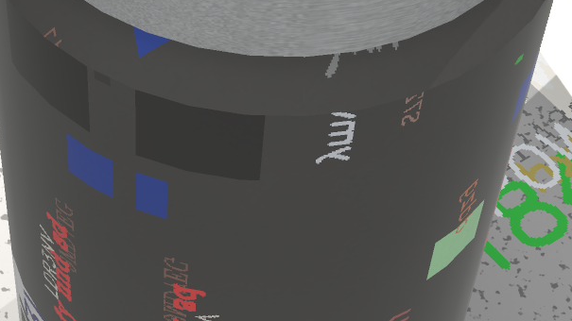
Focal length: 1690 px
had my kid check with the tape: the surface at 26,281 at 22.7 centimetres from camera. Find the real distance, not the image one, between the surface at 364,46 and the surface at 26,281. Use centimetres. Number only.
7.6
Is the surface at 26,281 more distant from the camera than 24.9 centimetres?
no
